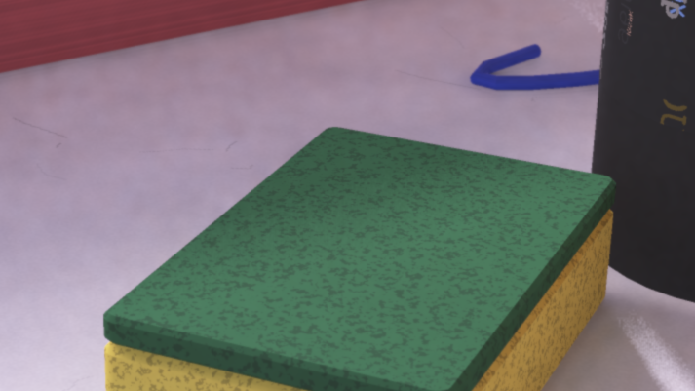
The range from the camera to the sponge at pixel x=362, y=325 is 0.348 m.
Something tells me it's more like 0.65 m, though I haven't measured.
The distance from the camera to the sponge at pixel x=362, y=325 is 0.348 m.
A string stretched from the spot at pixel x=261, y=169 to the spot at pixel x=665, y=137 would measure 0.117 m.
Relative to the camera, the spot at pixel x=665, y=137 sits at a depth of 0.418 m.
